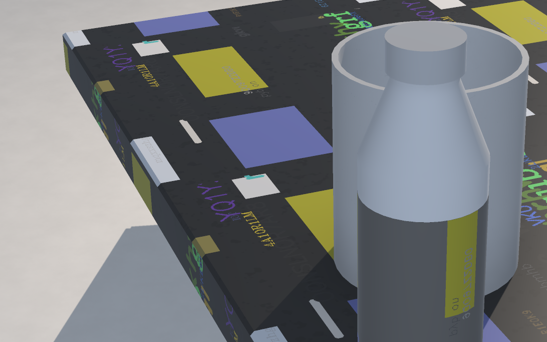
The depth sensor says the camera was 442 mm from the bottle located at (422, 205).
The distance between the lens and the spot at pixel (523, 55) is 541 mm.
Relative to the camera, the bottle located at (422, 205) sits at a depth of 442 mm.
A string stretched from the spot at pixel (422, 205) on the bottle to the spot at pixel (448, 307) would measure 39 mm.
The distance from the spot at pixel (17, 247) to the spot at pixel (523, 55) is 1276 mm.
